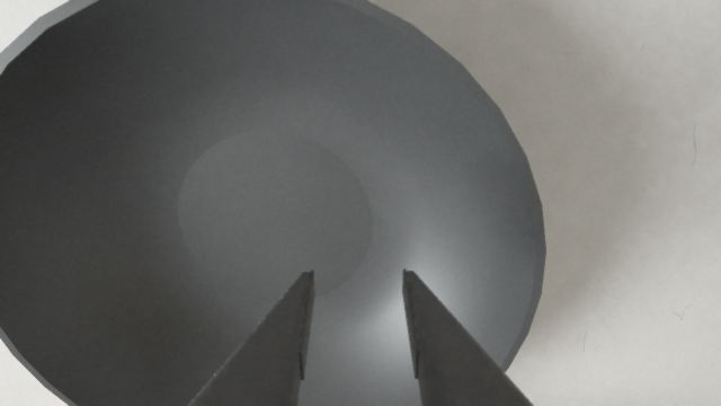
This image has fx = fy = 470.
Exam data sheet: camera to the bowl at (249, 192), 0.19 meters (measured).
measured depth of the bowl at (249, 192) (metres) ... 0.19
